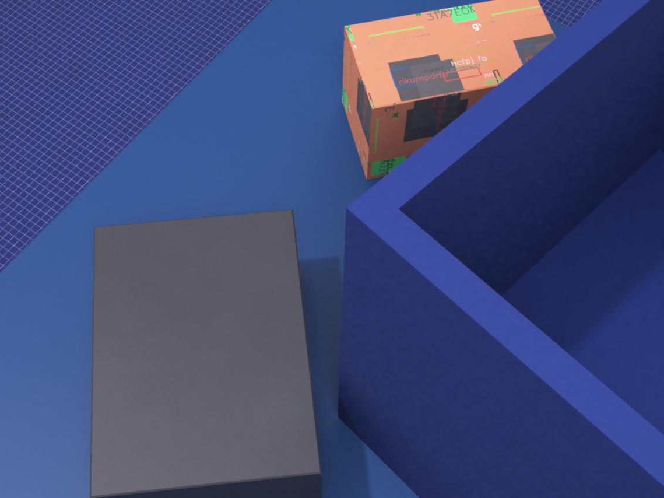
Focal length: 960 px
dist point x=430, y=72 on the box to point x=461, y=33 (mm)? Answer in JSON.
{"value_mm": 38}
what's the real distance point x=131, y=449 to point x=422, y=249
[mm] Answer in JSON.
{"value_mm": 200}
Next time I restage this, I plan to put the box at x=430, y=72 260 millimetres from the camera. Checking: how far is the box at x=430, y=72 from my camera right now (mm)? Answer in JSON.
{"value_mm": 581}
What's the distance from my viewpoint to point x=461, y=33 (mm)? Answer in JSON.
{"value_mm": 597}
